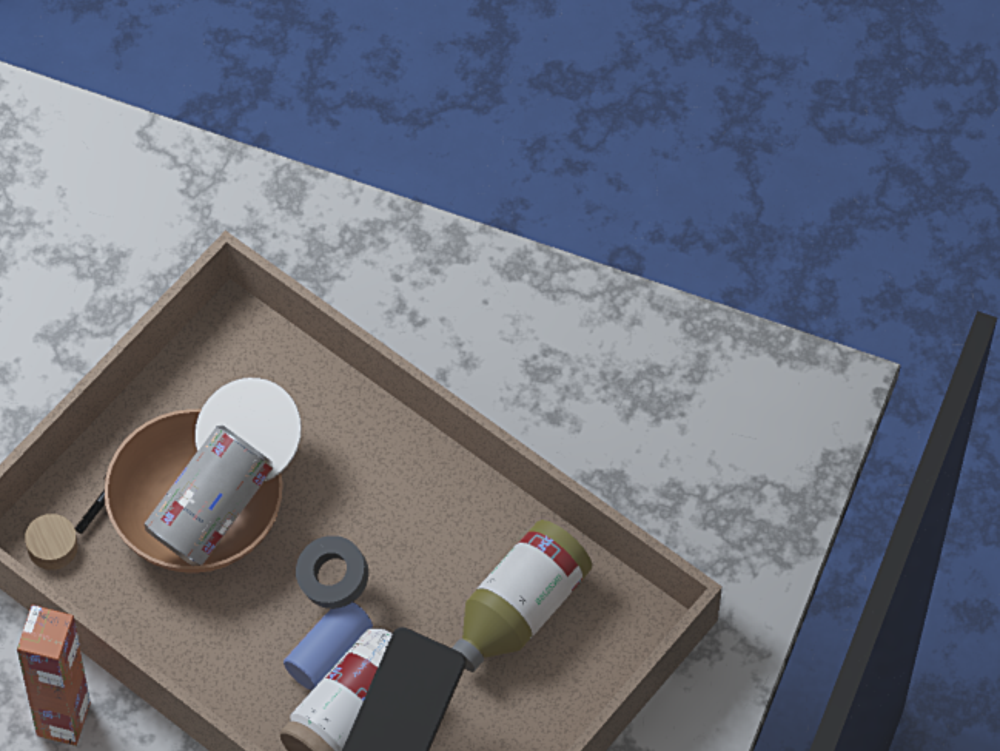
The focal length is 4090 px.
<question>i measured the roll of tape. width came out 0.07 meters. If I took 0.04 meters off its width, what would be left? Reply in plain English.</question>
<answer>That would be 0.03 meters.</answer>
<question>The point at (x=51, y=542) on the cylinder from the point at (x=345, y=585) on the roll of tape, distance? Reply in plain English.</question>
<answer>It comes to 0.29 meters.</answer>
